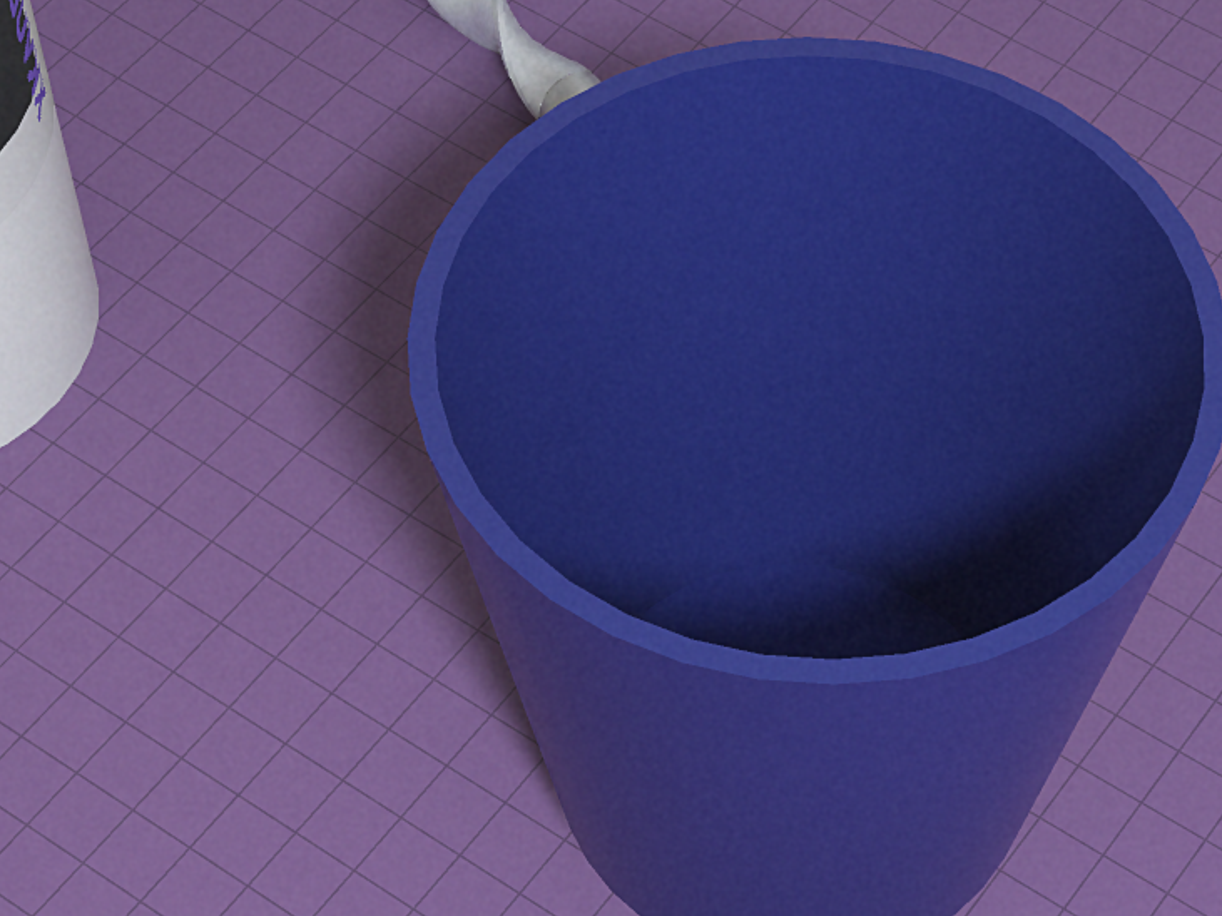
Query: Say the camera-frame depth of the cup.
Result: roughly 409 millimeters
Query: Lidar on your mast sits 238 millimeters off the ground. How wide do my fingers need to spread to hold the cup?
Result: roughly 87 millimeters
